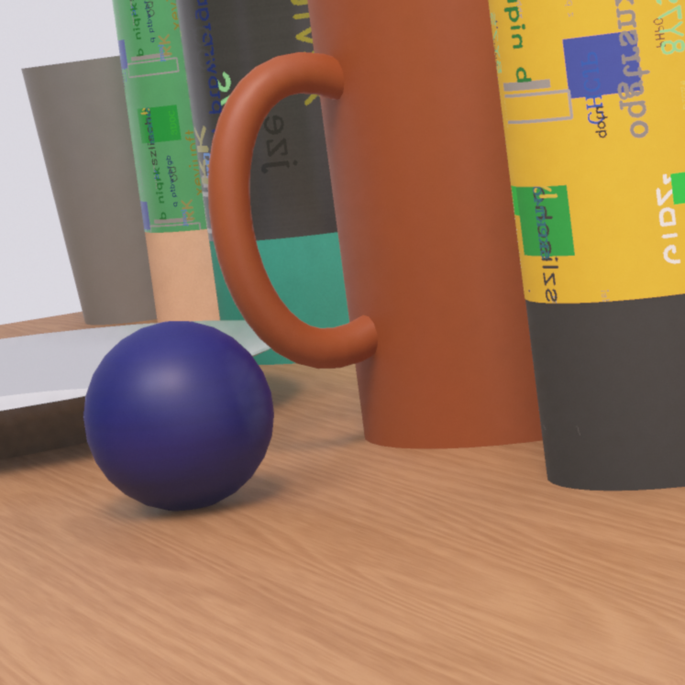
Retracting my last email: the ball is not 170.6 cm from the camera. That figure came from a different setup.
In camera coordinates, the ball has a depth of 58.6 cm.
